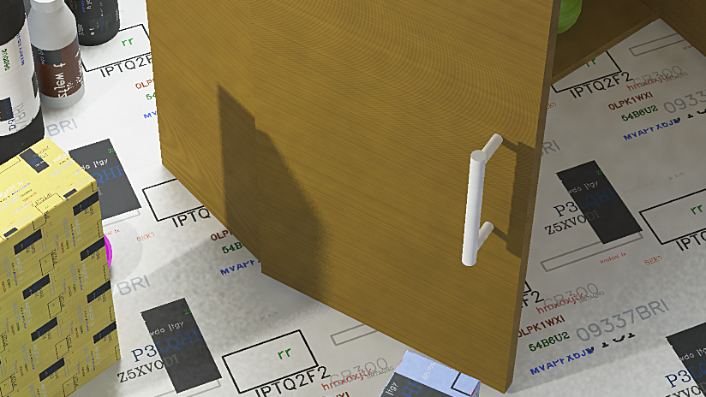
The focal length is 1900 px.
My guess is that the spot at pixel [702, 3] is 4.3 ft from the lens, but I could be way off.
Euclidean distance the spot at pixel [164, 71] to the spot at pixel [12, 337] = 0.9 ft
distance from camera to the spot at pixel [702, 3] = 5.9 ft
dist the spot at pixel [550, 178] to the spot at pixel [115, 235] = 1.3 ft
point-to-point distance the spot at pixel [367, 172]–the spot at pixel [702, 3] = 1.6 ft
